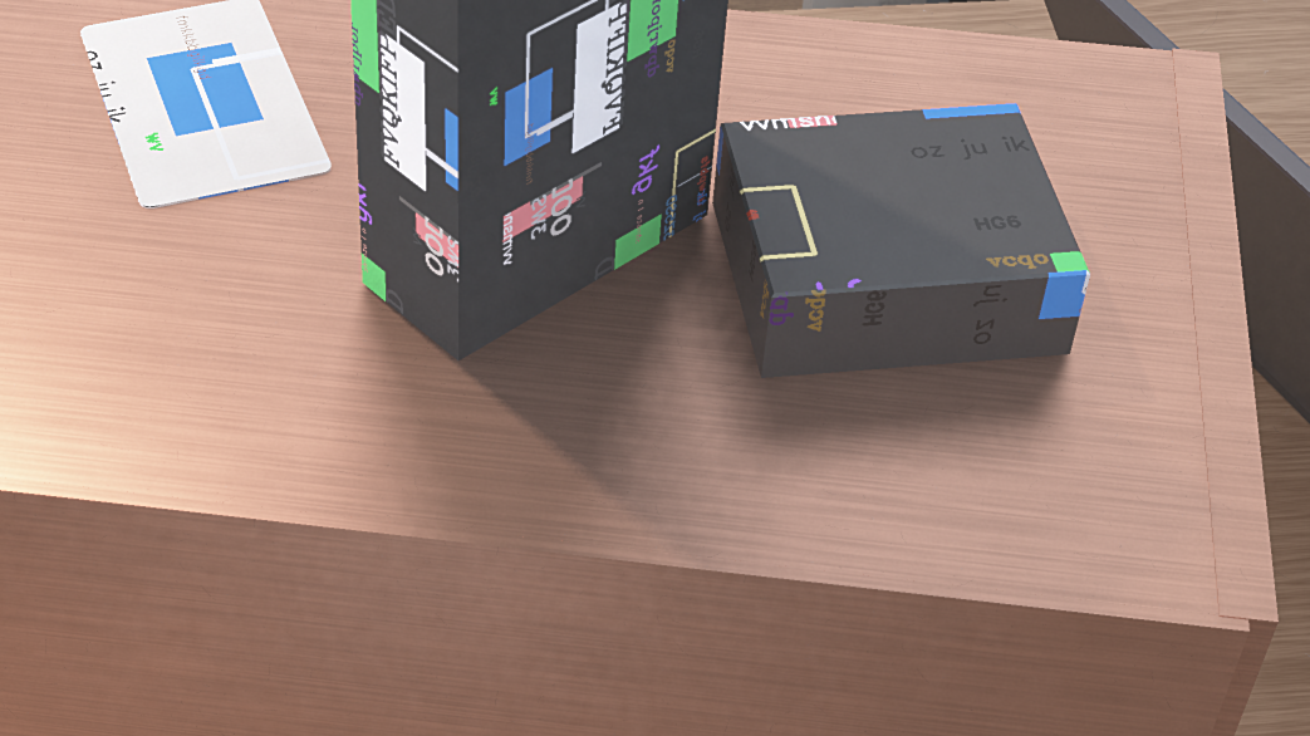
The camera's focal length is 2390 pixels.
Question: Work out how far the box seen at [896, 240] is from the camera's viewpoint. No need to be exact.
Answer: ~60 cm

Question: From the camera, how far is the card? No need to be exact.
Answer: ~68 cm

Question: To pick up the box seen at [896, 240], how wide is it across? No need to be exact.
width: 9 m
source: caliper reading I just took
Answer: Roughly 9 cm. The 9 m figure must have the wrong number or unit.

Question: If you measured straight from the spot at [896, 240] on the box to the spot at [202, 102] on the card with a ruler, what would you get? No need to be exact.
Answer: ~21 cm

